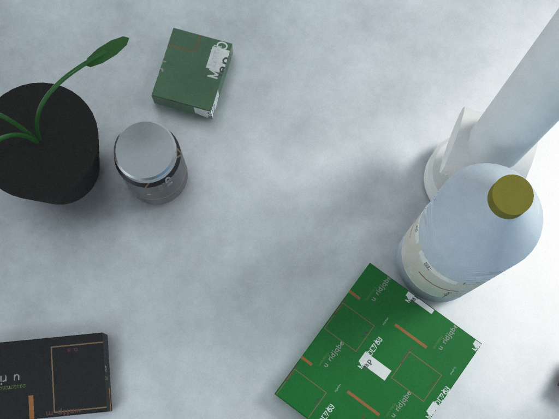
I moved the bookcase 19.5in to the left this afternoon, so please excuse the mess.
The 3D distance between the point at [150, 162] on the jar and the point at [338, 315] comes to 9.5in.
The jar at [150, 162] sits 35.3in from the camera.
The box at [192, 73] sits 39.3in from the camera.
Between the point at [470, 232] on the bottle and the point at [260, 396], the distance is 13in.
